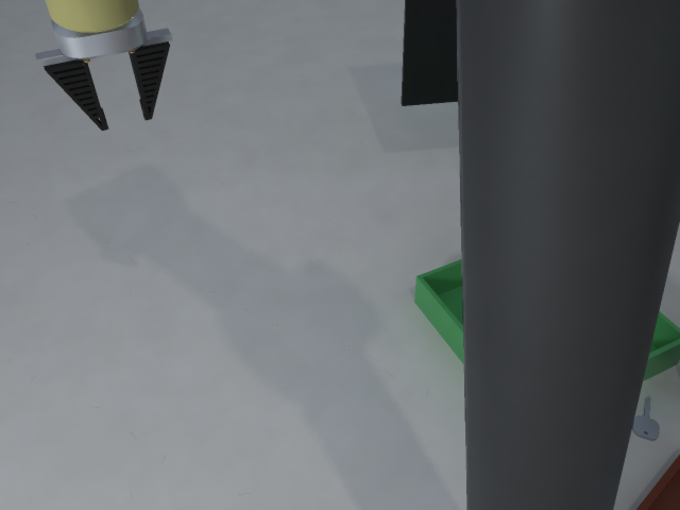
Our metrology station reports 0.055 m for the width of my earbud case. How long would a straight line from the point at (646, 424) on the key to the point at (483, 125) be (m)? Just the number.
0.6
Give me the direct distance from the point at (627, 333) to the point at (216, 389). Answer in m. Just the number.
0.579
